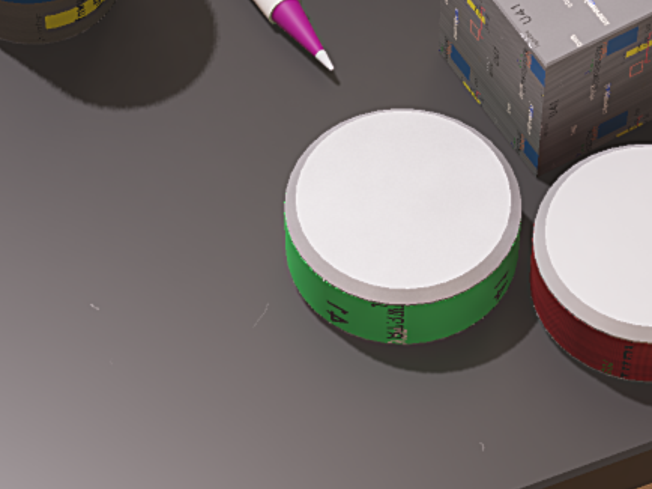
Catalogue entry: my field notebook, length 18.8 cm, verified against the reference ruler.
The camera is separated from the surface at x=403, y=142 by 115.4 cm.
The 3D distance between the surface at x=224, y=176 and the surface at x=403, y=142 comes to 7.5 cm.
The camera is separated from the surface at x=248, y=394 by 113.6 cm.
